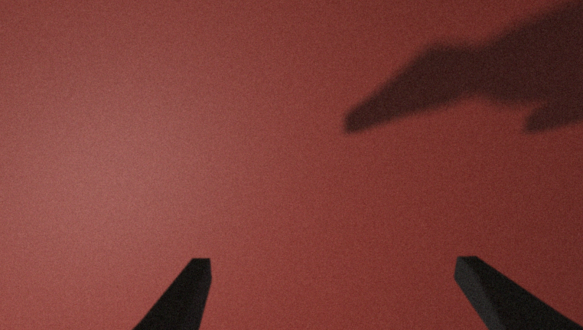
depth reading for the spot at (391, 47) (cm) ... 18
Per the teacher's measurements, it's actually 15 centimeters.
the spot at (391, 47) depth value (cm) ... 15
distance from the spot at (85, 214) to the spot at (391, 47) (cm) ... 16
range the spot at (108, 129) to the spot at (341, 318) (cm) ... 15
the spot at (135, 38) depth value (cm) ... 15
